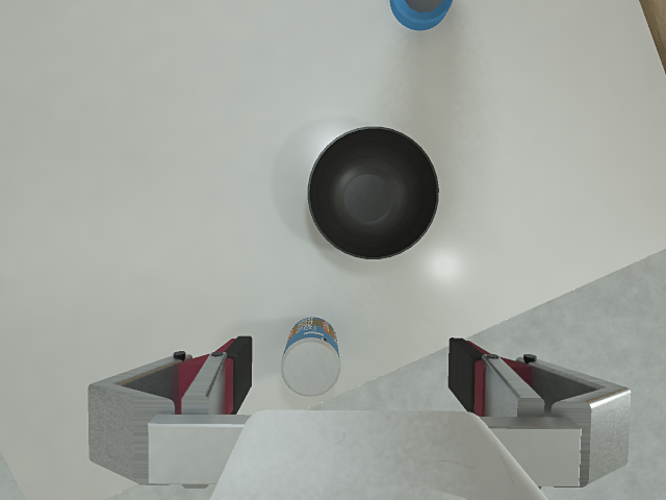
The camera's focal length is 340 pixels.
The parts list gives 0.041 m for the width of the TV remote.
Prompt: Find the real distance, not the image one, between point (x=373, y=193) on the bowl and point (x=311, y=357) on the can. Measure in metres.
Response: About 0.253 m

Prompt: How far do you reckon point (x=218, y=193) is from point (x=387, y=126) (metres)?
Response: About 0.274 m

